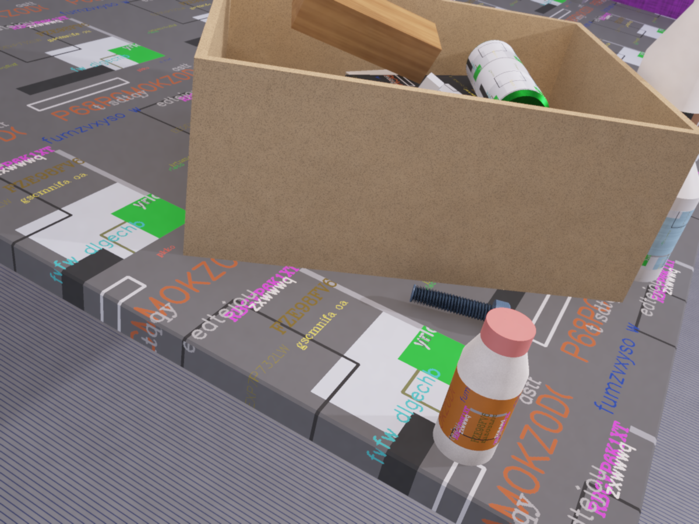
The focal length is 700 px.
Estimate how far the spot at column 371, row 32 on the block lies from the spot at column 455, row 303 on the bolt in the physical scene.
0.29 m

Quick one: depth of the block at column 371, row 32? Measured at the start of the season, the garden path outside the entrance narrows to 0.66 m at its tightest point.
0.684 m

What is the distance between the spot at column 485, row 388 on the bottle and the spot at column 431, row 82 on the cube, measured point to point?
0.368 m

